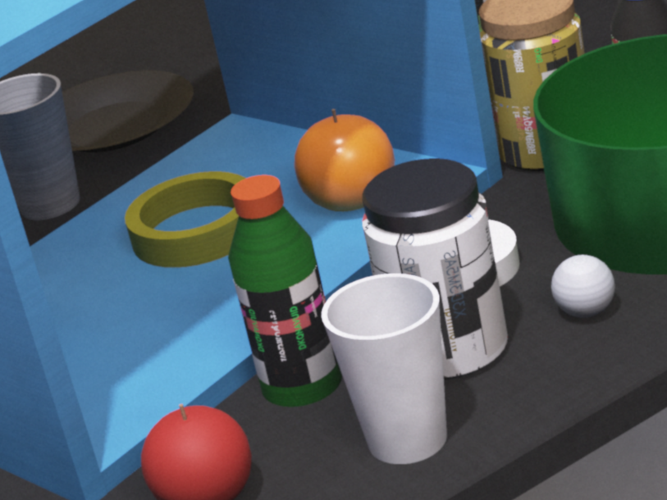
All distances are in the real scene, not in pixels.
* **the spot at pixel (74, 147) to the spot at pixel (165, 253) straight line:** 0.26 metres
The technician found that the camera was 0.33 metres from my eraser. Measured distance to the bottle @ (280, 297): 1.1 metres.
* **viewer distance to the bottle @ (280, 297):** 1.1 metres
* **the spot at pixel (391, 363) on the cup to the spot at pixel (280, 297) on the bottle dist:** 0.11 metres
